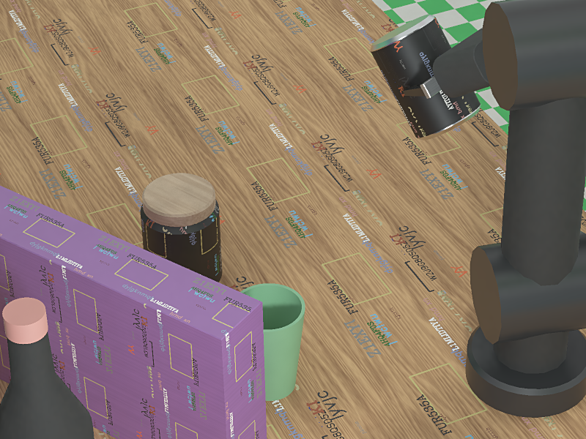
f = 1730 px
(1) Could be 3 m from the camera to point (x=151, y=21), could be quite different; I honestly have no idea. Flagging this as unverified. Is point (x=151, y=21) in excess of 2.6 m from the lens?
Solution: No
